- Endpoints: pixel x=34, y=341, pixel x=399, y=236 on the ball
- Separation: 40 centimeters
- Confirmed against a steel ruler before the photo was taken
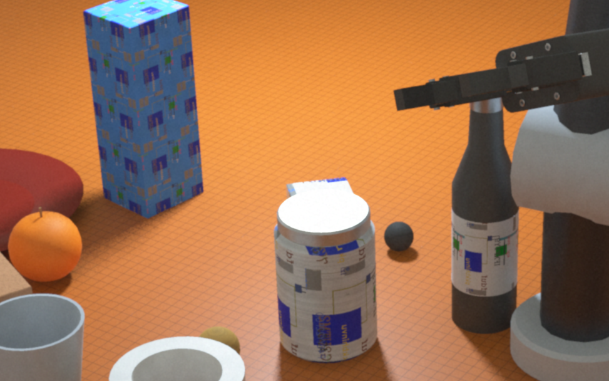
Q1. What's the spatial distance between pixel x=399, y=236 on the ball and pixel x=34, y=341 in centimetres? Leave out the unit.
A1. 40

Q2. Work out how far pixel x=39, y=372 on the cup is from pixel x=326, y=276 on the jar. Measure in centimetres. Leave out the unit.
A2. 26

